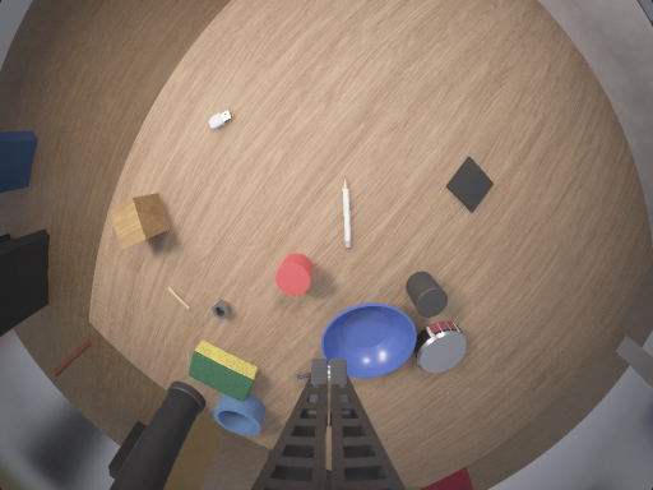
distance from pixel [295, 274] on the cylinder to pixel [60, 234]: 1936 millimeters
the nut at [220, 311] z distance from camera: 354 millimeters
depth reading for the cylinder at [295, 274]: 293 millimeters
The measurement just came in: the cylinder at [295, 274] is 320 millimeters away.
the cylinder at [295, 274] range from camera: 320 millimeters
